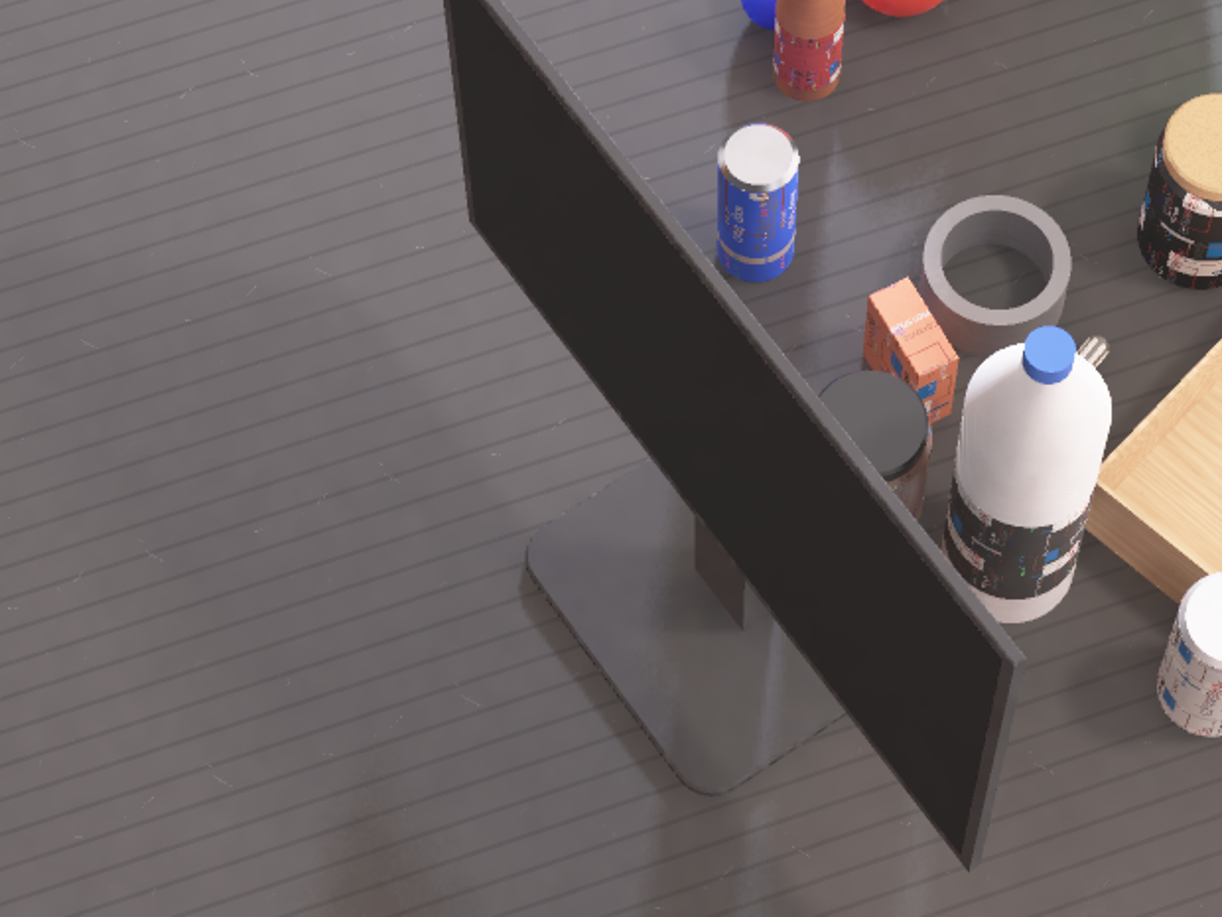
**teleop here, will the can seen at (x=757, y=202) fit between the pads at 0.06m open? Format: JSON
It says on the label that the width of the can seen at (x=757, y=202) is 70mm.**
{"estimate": false}

